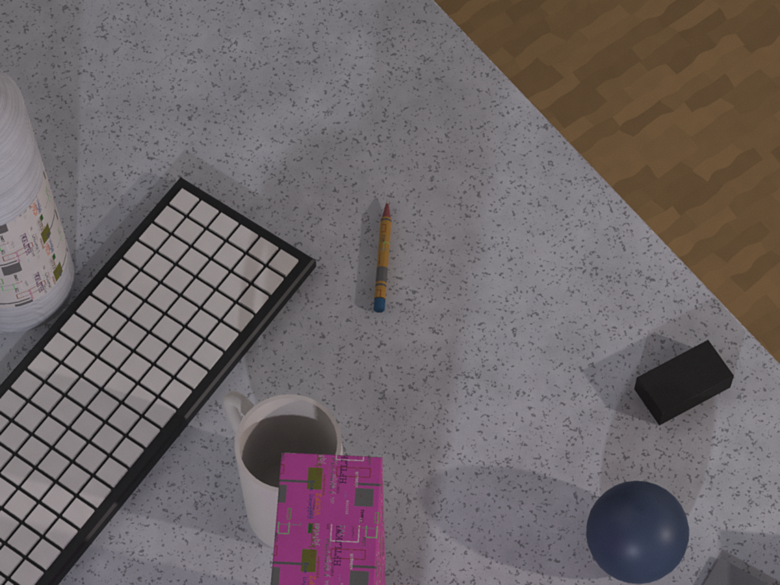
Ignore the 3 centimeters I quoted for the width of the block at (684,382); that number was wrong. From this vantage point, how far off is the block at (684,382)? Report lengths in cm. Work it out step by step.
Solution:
Actual size ~ 3.8 cm
Edge pixels: (671, 359), (696, 405)
Size in pixels = sqrt((696 - 671)**2 + (405 - 359)**2) = 52 px
Focal length ~ 2030 px
Distance = focal length * actual size / size in pixels = 2030 * 3.8 / 52 = 148.3 cm
